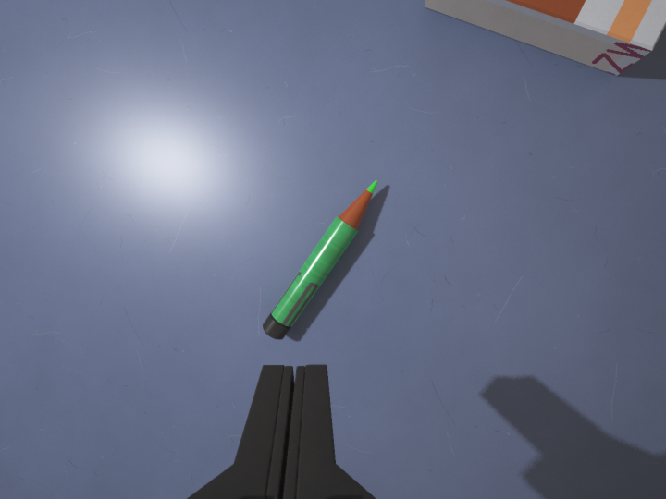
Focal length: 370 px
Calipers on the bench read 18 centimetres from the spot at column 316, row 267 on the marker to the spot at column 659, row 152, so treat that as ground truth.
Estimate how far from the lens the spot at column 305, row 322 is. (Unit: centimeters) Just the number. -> 21.7
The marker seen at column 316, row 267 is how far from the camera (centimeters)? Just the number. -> 19.9
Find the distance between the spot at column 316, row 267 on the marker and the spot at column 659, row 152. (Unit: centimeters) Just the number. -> 18
